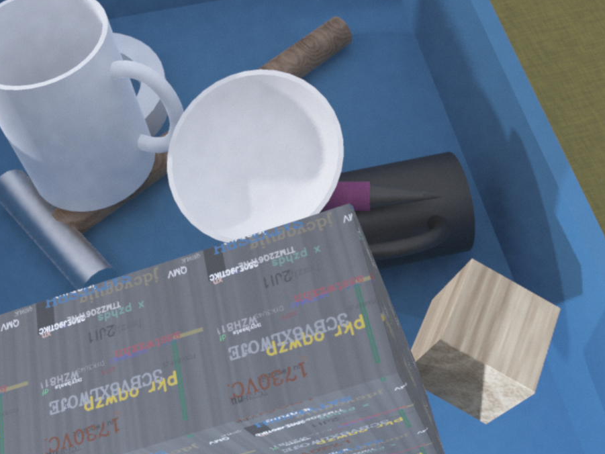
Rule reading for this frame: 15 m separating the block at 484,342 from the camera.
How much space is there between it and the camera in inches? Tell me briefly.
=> I think there's been a mix-up: it looks like 15 inches, not 15 m.
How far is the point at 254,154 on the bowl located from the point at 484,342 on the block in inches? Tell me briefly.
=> I'd say 7 inches.
